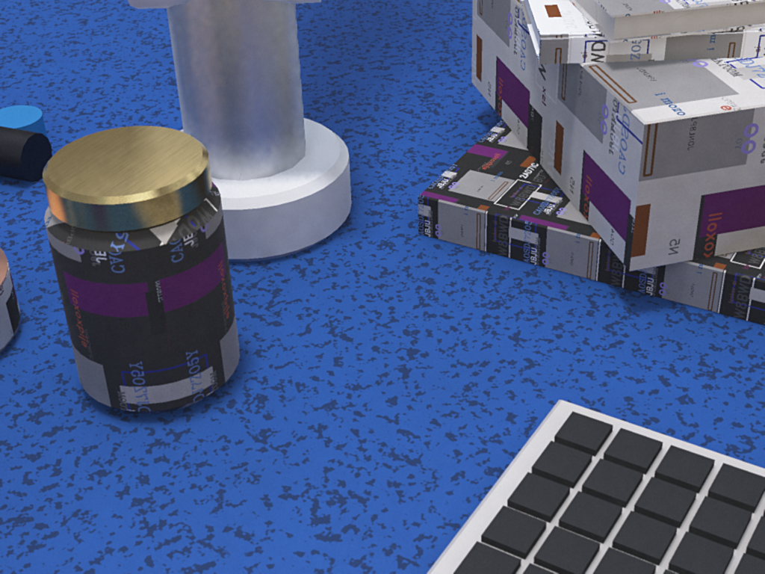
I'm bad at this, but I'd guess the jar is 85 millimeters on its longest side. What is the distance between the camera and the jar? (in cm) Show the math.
Real size ≈ 11.2 cm
Edge pixels: (115, 128), (176, 409)
Apparent size = √((176 - 115)² + (409 - 128)²) = 288 px
Focal length ≈ 1160 px
Depth = focal length · real size / apparent size = 1160 · 11.2 / 288 = 45.1 cm
